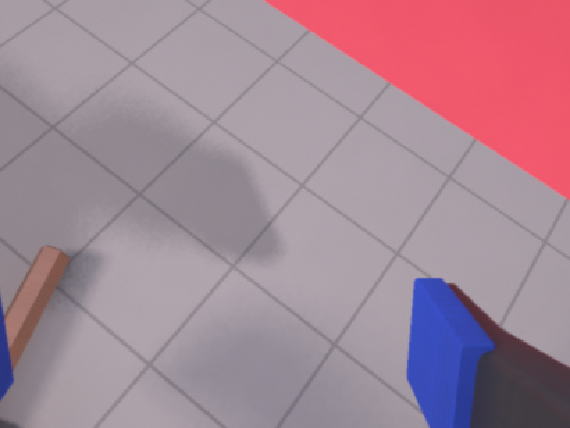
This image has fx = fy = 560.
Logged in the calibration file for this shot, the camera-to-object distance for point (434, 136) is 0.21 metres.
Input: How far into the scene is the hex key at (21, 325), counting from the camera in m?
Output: 0.144 metres
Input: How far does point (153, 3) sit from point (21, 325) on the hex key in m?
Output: 0.132 metres
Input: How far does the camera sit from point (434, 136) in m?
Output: 0.21 metres
